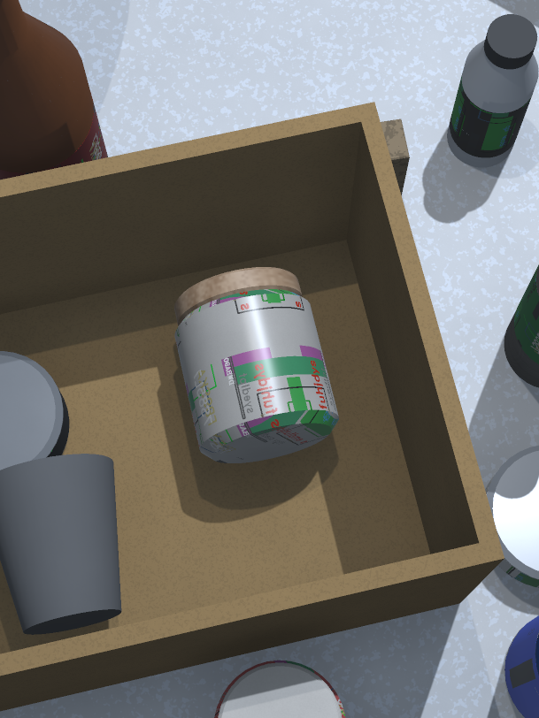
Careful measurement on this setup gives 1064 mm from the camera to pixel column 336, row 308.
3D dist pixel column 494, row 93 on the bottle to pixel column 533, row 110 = 137 mm
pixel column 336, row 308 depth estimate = 1064 mm
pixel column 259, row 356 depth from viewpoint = 943 mm
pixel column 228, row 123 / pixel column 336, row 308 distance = 187 mm
